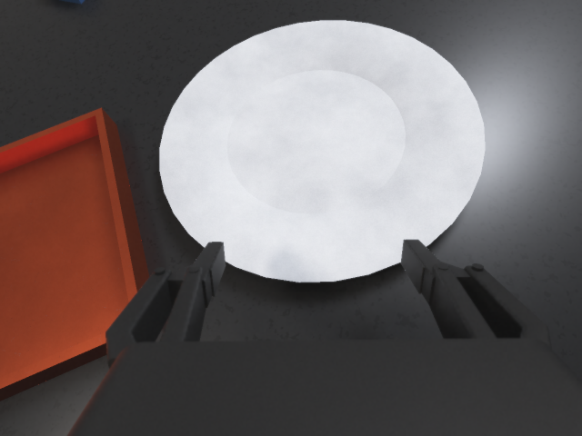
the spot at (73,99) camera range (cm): 34
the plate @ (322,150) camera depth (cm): 27
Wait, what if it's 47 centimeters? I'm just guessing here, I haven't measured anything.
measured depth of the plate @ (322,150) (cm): 27
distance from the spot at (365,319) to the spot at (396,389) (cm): 15
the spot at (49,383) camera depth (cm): 22
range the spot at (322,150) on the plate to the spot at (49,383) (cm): 25
